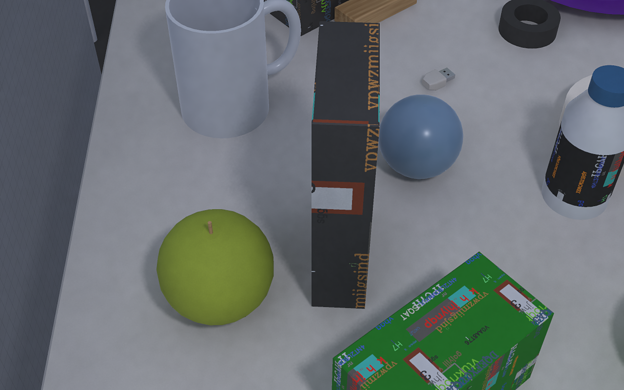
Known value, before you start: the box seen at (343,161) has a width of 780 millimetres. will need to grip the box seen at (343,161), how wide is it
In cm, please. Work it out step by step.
780 millimetres can't be right, so I'll go by the picture.
Distance ≈ 49.2 cm
Endpoints: (311, 164), (376, 166)
Size in the image = √((376 − 311)² + (166 − 164)²) = 65 px
Focal length ≈ 850 px
Physical size = distance × size in the image / focal length = 49.2 × 65 / 850 = 3.8 cm
